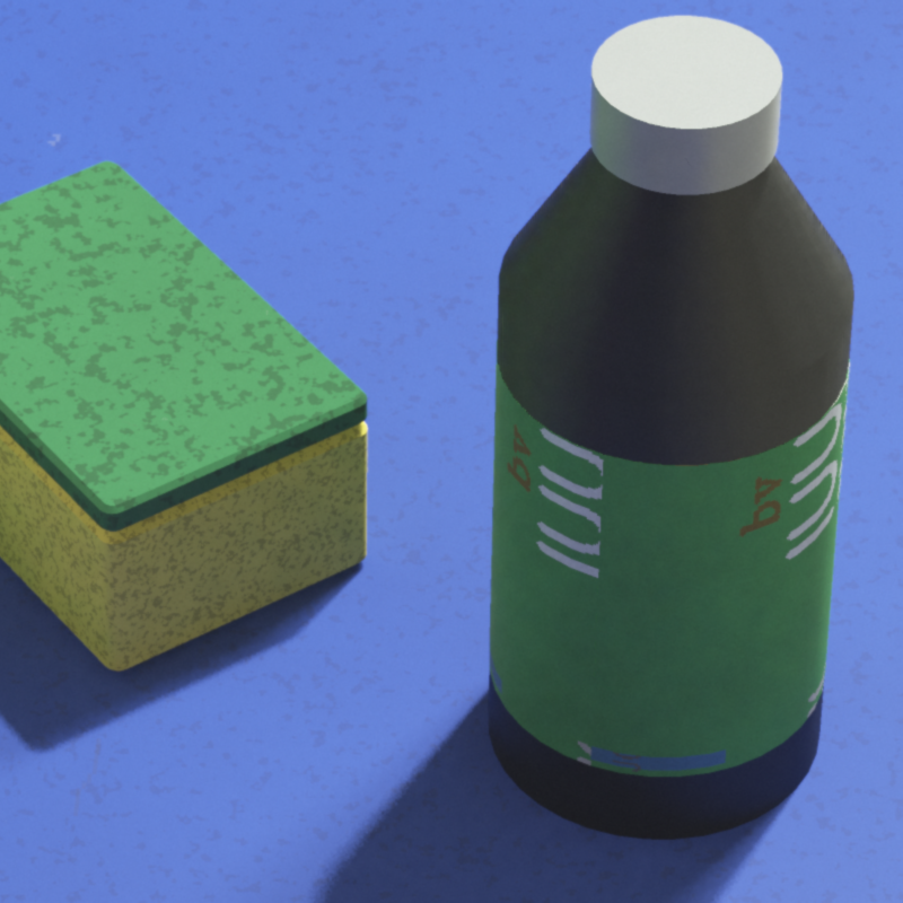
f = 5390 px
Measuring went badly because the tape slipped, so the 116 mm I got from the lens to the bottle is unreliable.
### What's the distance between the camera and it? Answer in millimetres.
Estimated at 864 mm.

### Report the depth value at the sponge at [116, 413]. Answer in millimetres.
Roughly 948 mm from the viewpoint.

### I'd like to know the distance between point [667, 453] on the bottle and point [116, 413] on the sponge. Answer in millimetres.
It comes to 122 mm.

